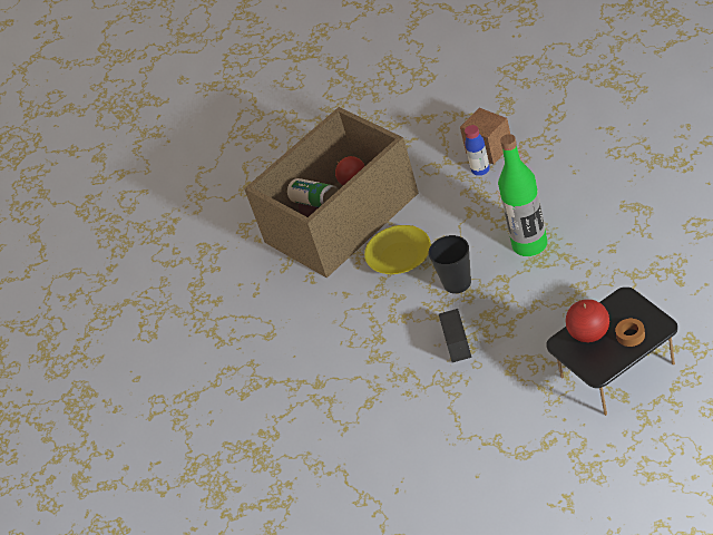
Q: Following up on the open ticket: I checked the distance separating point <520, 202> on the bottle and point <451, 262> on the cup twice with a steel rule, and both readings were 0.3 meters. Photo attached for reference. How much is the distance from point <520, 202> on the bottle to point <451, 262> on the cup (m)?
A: 0.3 meters
